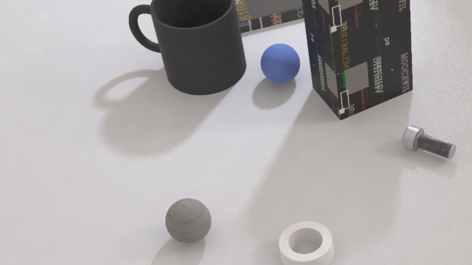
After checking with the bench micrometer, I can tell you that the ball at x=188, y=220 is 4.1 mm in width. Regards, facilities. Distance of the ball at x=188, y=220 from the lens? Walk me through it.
4.1 mm can't be right, so I'll go by the picture.
True size: about 4.1 cm
Endpoints: (165, 220), (211, 220)
Size in the image = 211 - 165 = 46 px
Focal length: about 1050 px
Depth = focal length * true size / size in the image = 1050 * 4.1 / 46 = 93.6 cm
